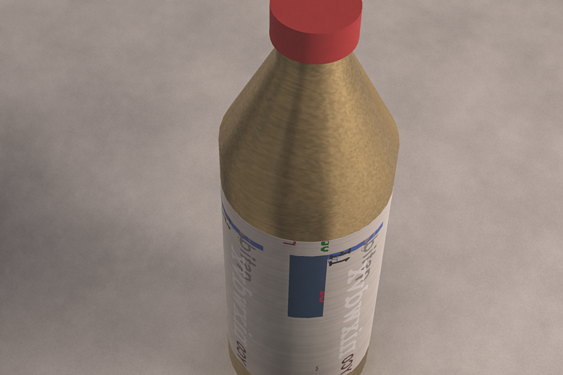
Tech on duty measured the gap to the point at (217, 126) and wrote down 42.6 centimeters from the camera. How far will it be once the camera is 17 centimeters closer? 25.6 centimeters
